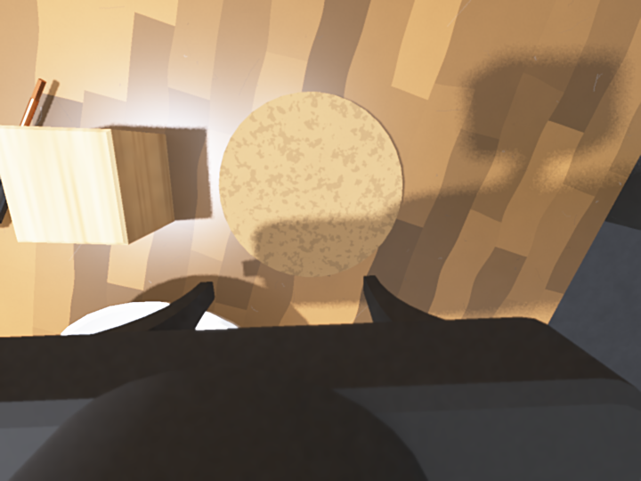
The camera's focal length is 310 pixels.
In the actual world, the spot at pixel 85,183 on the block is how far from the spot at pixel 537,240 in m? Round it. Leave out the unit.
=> 0.22
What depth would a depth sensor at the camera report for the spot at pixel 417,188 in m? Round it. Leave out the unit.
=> 0.17
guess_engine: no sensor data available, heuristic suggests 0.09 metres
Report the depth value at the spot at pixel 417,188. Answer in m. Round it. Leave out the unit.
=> 0.17
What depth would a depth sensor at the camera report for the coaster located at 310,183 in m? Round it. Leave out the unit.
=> 0.16
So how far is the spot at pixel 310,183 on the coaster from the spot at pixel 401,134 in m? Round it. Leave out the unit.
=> 0.05
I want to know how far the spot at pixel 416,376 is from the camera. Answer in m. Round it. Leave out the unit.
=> 0.05
